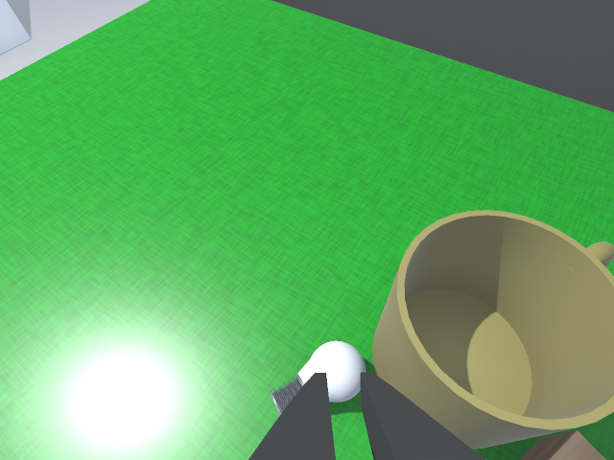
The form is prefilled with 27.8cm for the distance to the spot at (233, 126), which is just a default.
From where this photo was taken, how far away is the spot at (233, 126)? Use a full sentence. The distance from the camera to the spot at (233, 126) is 33.1cm.
